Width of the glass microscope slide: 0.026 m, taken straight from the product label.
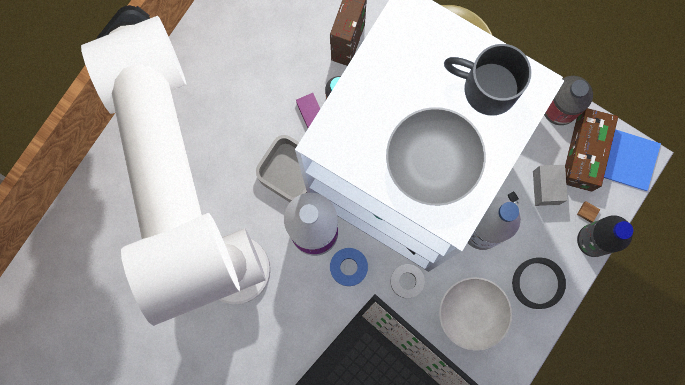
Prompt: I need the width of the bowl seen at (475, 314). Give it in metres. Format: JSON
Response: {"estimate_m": 0.13}

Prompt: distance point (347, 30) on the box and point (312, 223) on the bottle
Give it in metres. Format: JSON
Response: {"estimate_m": 0.38}

